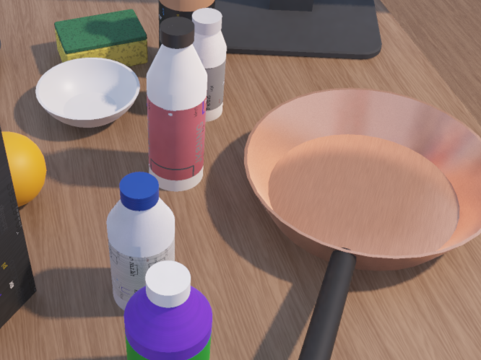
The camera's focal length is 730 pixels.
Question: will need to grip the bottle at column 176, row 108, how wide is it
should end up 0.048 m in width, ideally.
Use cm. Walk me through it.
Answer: Distance from the camera: about 66.9 cm
Endpoints: (147, 103), (206, 103)
Span in pixels = 206 - 147 = 59 px
Actual span = distance from the camera * span in pixels / focal length = 66.9 * 59 / 730 = 5.4 cm
